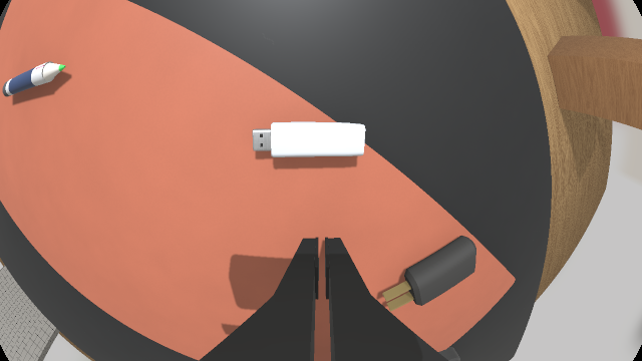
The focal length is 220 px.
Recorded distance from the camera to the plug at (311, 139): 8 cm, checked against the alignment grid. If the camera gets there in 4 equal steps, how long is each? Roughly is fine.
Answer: 2 cm
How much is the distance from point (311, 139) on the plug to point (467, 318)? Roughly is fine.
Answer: 25 cm
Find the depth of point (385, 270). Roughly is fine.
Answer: 12 cm
